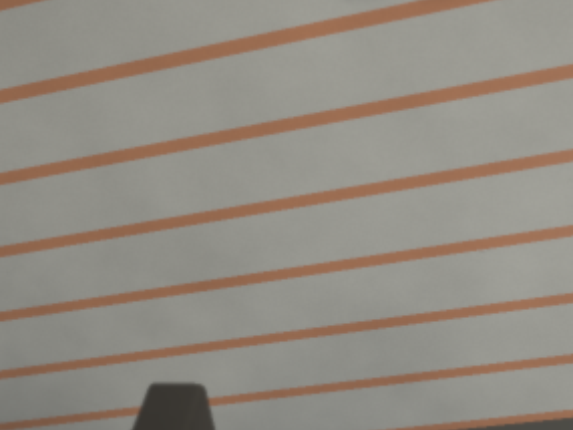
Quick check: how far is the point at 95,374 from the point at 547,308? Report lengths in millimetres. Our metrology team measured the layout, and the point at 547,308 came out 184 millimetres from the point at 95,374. The stated value is 184 millimetres.
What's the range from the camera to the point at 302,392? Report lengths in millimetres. 338 millimetres.
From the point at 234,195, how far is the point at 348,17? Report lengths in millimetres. Straight line: 80 millimetres.
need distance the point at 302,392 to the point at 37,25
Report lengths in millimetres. It comes to 172 millimetres.
